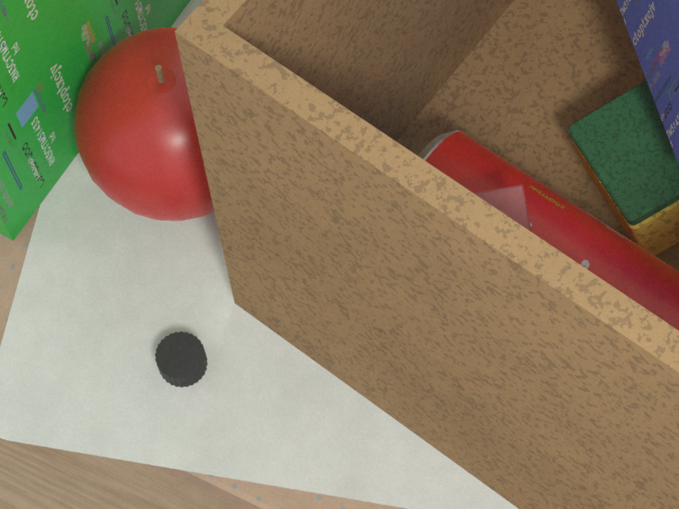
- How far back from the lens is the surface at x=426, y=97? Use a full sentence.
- Measured from the camera, the surface at x=426, y=97 is 658 mm away.
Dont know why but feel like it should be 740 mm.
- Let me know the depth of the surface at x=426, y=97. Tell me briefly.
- The surface at x=426, y=97 is at a depth of 658 mm.
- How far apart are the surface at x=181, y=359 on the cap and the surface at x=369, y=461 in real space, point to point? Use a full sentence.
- The surface at x=181, y=359 on the cap and the surface at x=369, y=461 are 87 mm apart.
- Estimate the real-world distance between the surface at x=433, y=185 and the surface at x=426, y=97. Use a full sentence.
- The Euclidean distance from the surface at x=433, y=185 to the surface at x=426, y=97 measures 254 mm.
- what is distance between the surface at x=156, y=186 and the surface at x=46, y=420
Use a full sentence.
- The surface at x=156, y=186 and the surface at x=46, y=420 are 108 mm apart.
